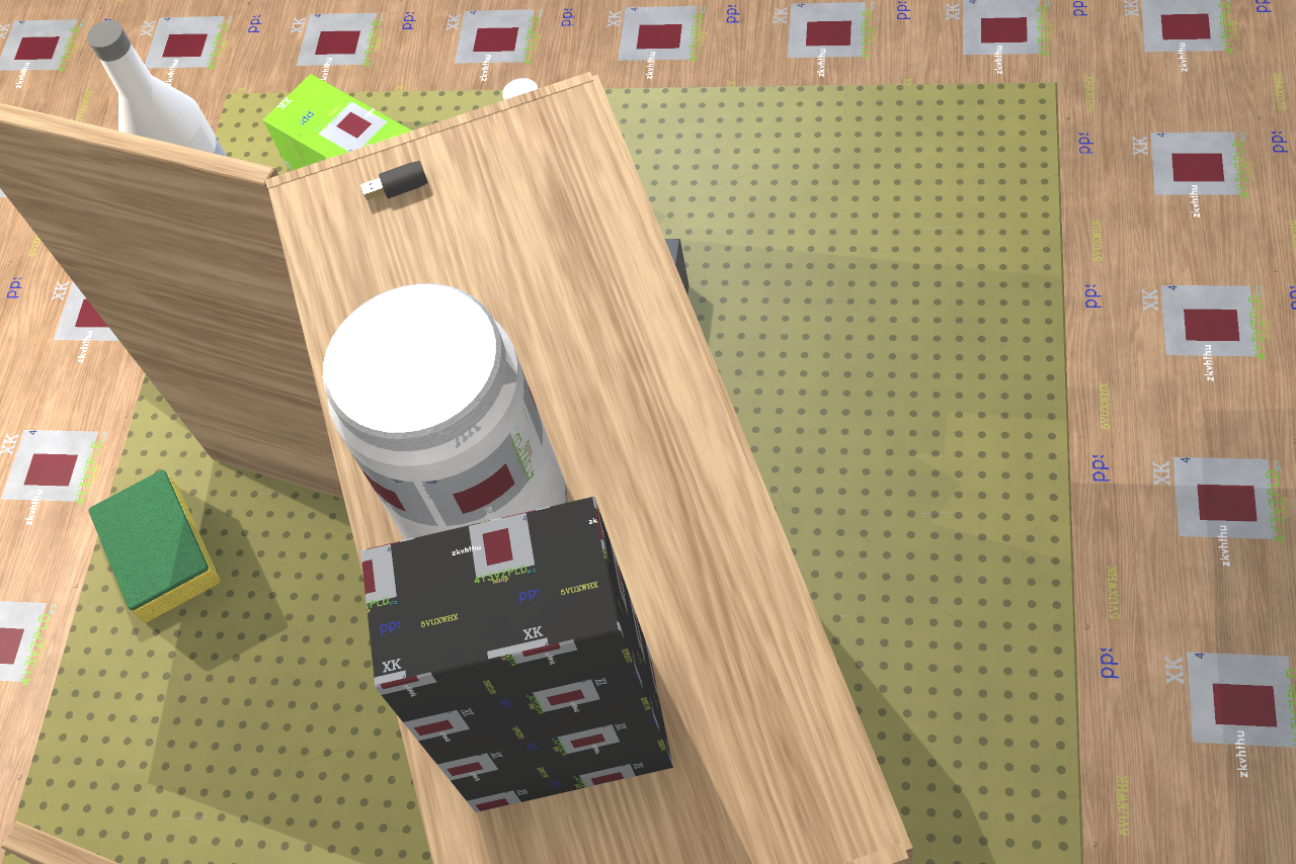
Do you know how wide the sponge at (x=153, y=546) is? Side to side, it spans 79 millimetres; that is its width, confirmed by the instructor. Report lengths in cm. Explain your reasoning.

Actual size: about 7.9 cm, as given
Answer: 7.9 cm
